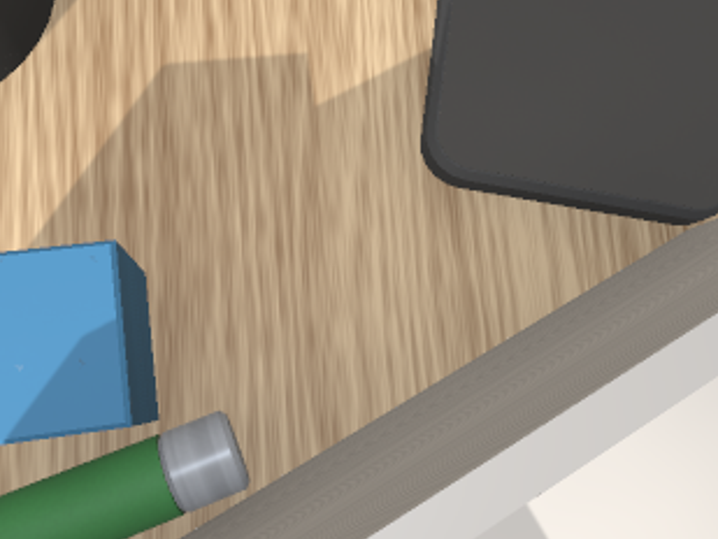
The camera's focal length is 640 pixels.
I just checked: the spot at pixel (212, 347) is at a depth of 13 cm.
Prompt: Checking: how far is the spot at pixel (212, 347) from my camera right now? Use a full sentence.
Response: Relative to the camera, the spot at pixel (212, 347) sits at a depth of 13 cm.

